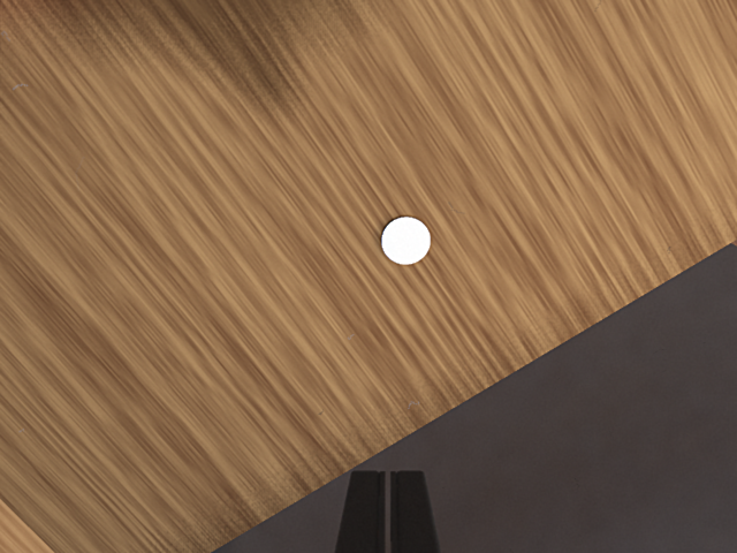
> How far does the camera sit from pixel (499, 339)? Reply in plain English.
Roughly 32.6 cm from the viewpoint.
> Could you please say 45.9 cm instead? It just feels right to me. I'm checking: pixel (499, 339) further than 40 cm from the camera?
No
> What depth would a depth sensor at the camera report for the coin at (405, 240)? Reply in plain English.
I'd say 30.8 cm.
